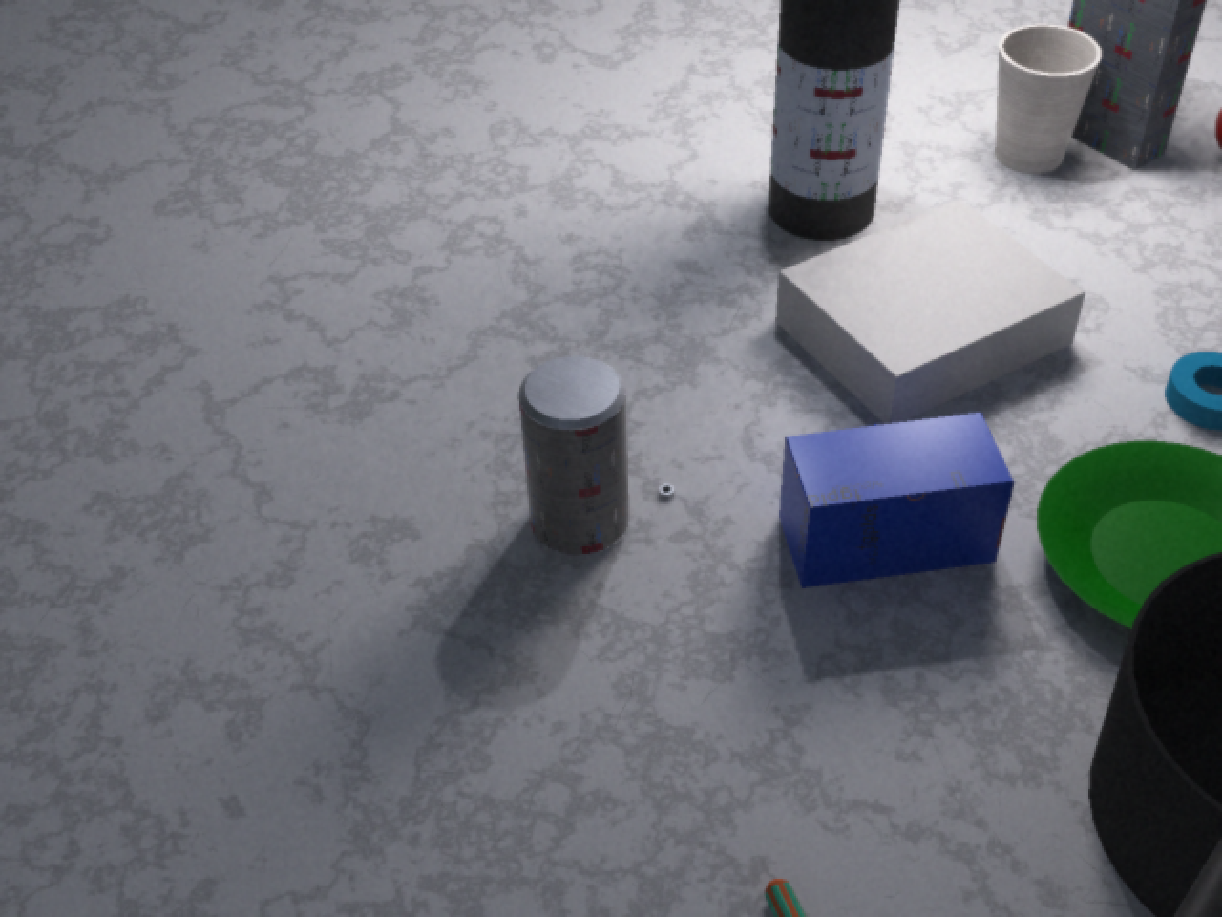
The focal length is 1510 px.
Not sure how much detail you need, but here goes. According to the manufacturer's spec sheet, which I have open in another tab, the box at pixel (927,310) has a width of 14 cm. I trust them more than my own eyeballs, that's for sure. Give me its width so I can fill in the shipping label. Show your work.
Real span = 14.0 cm (from the question)
No estimate is needed, so the answer is 14.0 cm.
